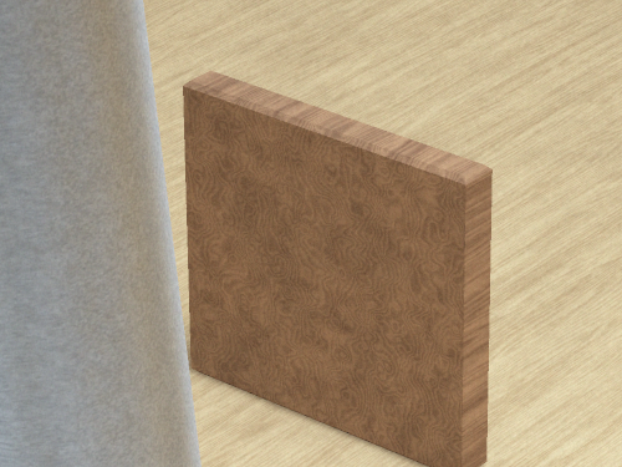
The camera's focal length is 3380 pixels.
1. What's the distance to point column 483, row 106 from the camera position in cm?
308 centimetres
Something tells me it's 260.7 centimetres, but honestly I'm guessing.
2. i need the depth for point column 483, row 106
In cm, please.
308 centimetres
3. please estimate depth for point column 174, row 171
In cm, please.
296.8 centimetres
